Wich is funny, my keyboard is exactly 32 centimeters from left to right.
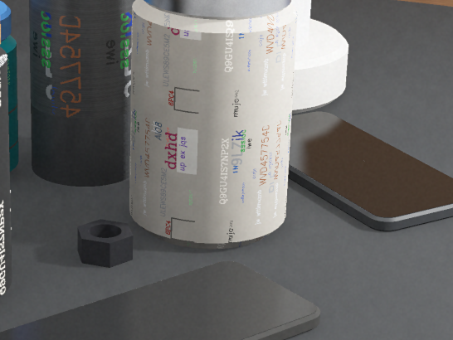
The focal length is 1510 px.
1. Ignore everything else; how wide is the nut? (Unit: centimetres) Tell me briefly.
Just about 2.7 centimeters.
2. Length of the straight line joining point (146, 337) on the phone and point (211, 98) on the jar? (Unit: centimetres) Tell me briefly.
Around 13.3 centimeters, point to point.
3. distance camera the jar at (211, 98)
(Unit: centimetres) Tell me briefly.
The jar at (211, 98) sits about 73.6 centimeters away.
